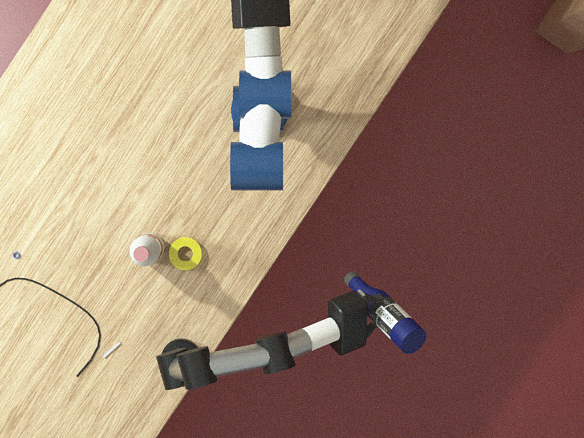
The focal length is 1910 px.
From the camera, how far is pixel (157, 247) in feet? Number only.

12.5

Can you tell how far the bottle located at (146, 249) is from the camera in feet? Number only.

12.2

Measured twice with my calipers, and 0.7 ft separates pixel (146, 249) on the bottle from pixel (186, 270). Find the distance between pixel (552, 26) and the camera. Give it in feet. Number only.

13.2

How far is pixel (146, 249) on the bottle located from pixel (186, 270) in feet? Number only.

0.7

